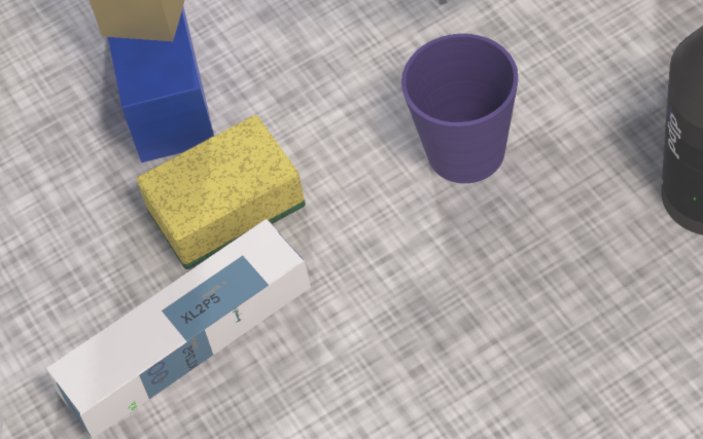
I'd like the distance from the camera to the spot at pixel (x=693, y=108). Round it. 109 cm
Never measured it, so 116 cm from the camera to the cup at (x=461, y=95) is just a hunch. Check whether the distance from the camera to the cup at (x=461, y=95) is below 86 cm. No
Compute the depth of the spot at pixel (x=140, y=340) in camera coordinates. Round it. 116 cm
